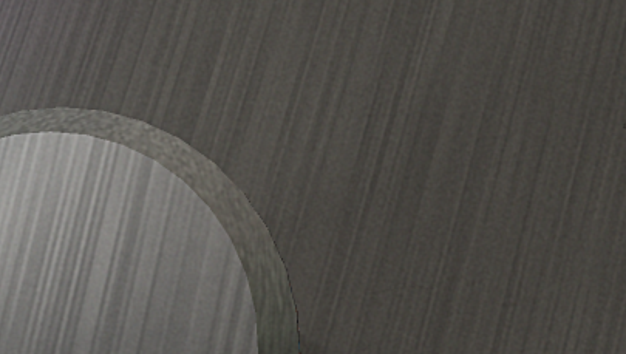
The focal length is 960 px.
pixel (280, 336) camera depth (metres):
0.096
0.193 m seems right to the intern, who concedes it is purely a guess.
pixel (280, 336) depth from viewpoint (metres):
0.096
